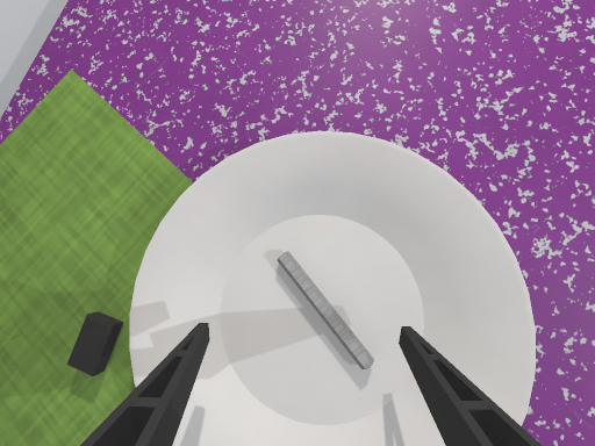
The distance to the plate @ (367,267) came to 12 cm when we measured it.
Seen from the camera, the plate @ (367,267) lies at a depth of 12 cm.
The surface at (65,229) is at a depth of 14.1 cm.
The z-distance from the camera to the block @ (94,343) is 12.3 cm.
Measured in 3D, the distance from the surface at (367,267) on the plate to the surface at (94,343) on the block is 12.2 cm.
